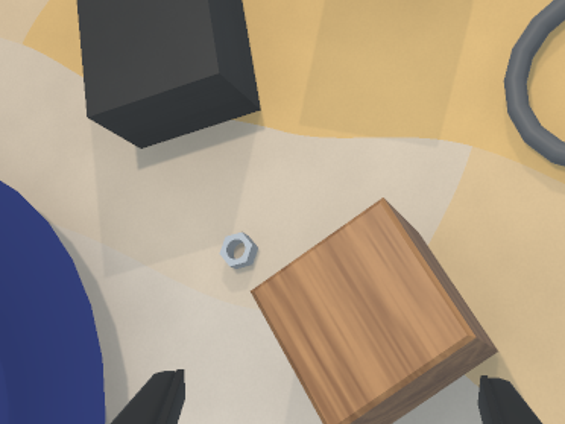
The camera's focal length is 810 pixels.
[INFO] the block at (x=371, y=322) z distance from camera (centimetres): 19
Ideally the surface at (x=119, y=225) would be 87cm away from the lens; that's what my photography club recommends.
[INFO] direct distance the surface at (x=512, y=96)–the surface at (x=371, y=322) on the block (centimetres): 8
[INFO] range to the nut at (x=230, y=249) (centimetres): 25
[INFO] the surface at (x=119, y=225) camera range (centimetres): 27
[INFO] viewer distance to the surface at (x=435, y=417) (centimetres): 22
